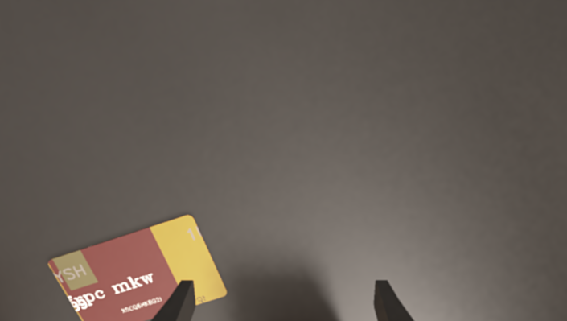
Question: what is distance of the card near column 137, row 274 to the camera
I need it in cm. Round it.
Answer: 23 cm

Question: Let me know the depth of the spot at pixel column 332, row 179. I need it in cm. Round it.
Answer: 22 cm

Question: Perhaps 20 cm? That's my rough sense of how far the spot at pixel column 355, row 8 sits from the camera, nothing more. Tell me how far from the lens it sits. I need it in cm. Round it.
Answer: 19 cm

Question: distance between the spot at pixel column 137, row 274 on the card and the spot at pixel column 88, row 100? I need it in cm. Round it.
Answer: 10 cm

